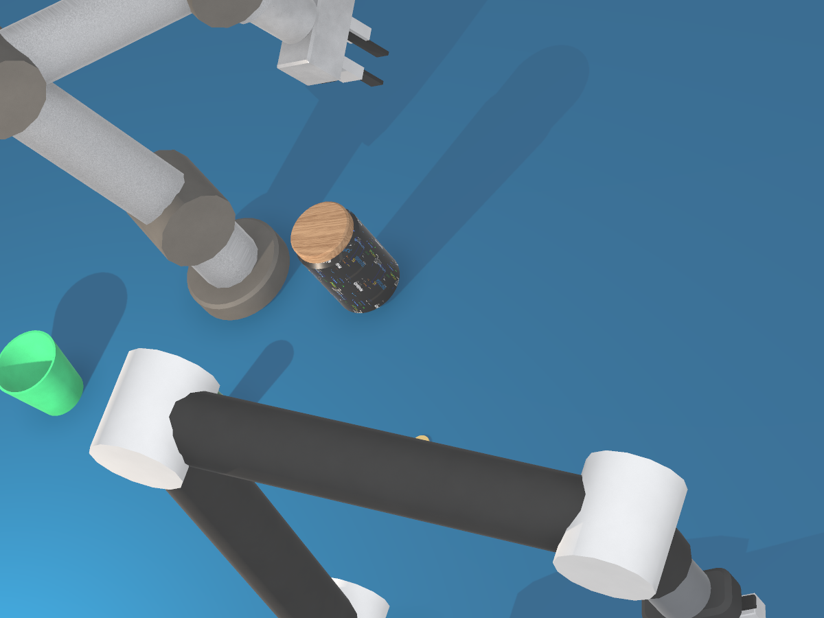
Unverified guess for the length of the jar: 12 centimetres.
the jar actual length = 14 centimetres
